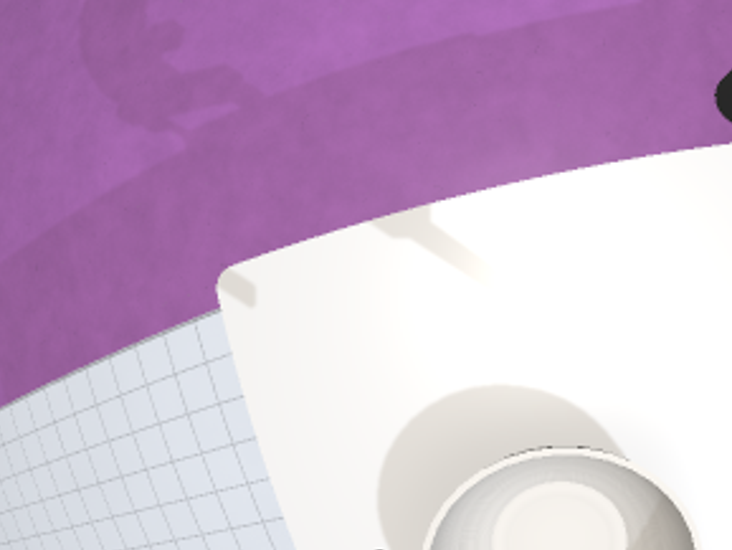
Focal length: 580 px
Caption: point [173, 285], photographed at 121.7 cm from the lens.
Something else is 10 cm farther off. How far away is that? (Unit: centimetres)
131.7 cm.

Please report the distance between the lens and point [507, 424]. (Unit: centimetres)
~29.2 cm.

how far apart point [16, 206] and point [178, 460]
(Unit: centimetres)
~134.9 cm.

